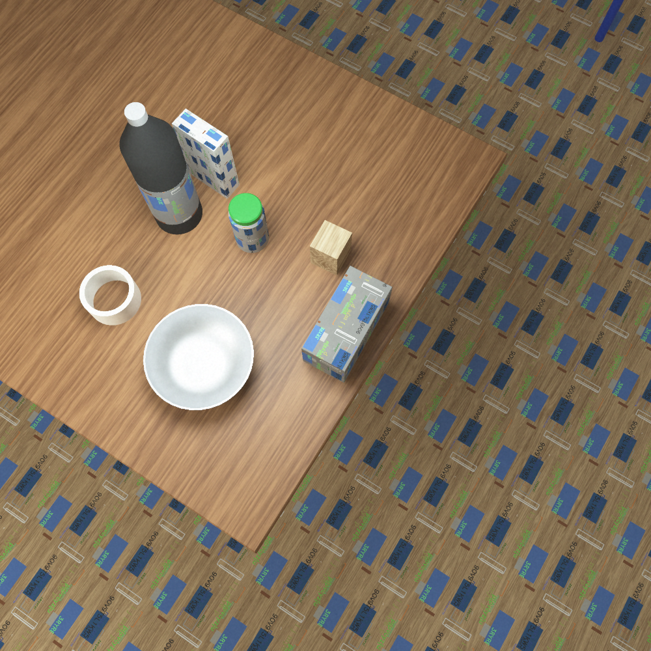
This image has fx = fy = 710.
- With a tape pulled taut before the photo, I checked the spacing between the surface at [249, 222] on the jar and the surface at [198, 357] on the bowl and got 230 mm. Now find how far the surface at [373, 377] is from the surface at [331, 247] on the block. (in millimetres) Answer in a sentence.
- It comes to 711 mm.
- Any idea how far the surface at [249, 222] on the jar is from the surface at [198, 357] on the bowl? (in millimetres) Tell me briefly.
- 230 mm
